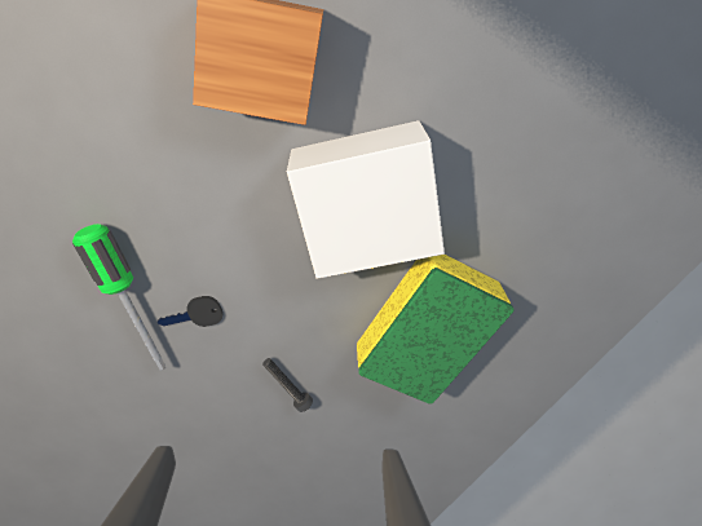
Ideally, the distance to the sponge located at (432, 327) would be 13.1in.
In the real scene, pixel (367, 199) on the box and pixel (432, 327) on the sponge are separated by 4.1in, point to point.
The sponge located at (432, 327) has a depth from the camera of 13.4in.
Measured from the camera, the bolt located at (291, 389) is 15.6in away.
